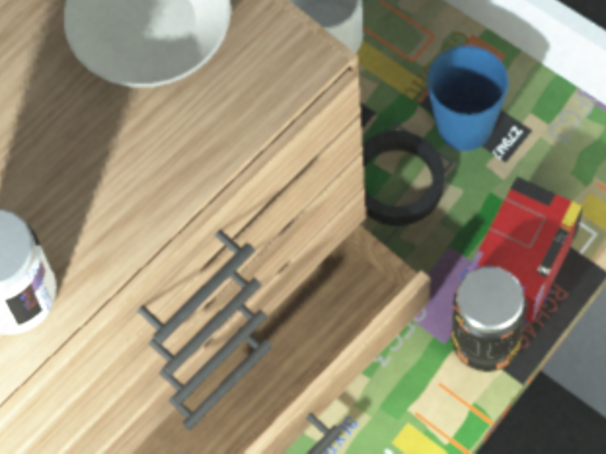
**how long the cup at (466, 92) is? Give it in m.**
Approx. 0.11 m

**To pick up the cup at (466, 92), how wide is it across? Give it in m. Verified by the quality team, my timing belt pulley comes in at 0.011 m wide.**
Approx. 0.08 m

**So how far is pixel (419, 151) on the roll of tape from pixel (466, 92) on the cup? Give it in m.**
Approx. 0.08 m

